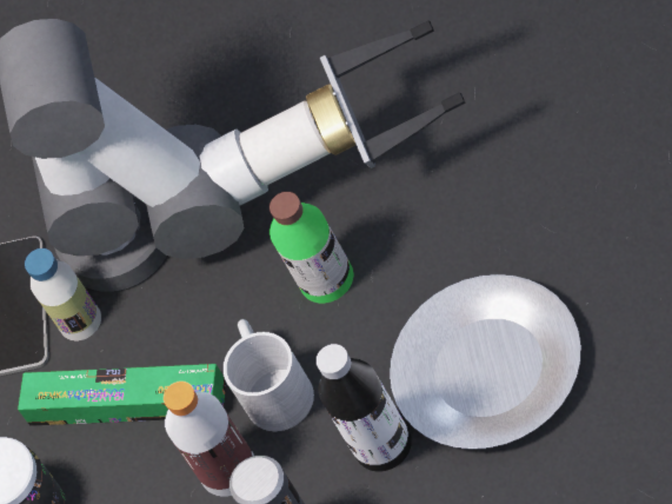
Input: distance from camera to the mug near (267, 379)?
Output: 3.95 metres.
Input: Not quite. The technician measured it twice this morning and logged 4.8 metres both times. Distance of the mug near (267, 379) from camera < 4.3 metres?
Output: No.
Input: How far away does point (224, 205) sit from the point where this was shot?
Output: 4.8 metres.
